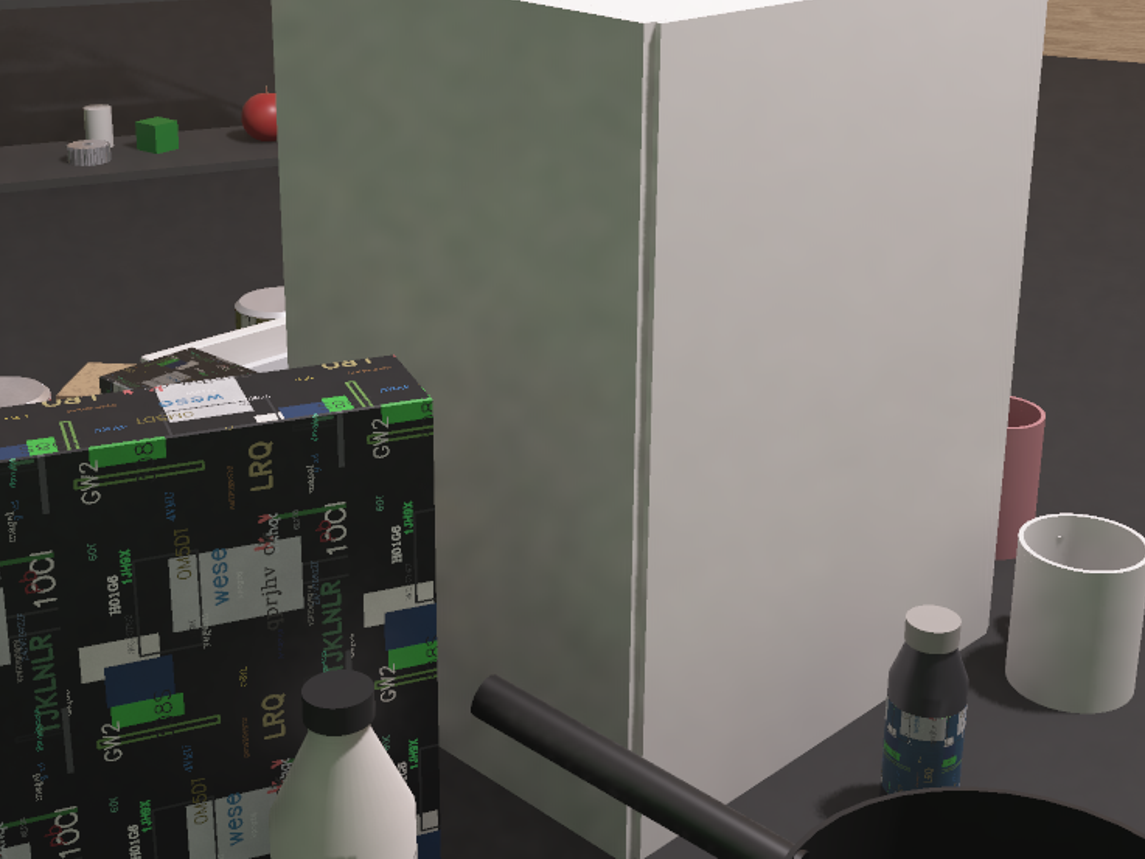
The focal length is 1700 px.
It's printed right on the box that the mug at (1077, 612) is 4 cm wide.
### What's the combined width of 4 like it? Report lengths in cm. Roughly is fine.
16 cm

